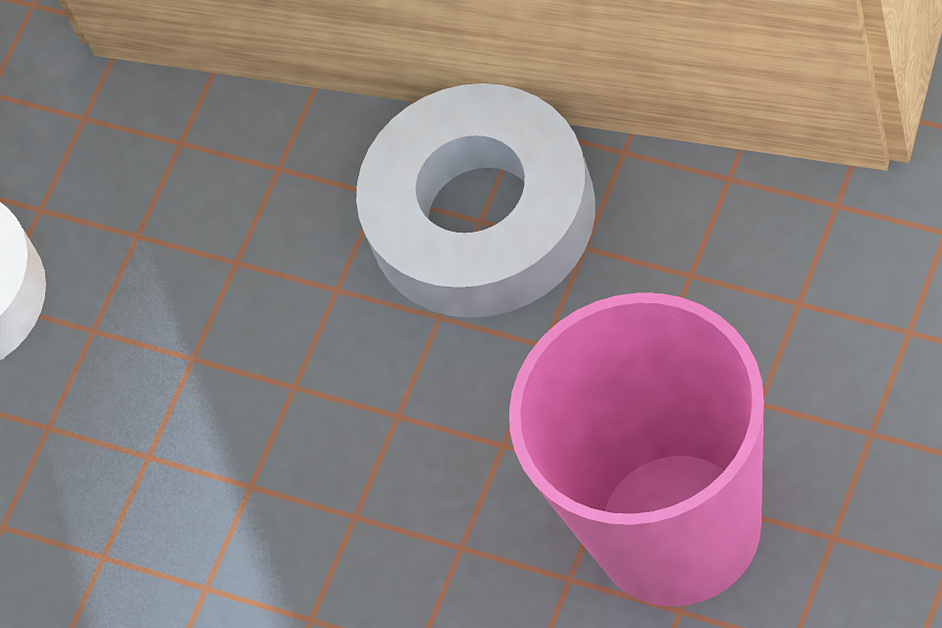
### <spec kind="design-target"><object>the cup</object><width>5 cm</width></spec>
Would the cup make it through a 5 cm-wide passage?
No.

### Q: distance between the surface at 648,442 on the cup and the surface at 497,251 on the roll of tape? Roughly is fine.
Around 7 cm.

